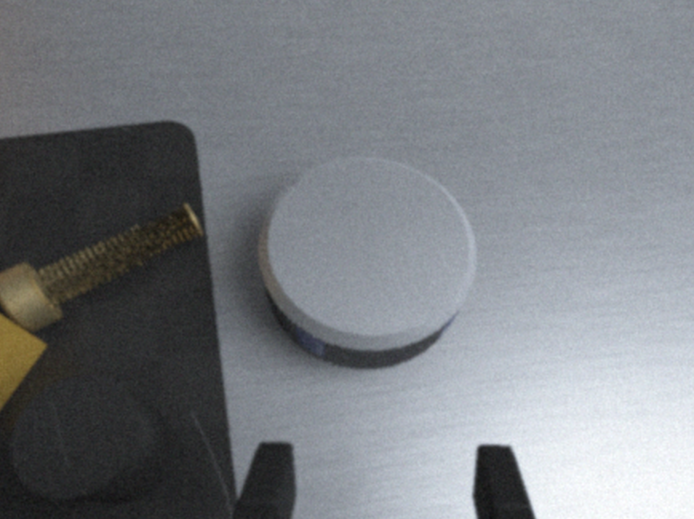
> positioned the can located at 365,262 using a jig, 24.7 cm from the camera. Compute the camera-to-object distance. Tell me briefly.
The can located at 365,262 is at a depth of 24.7 cm.
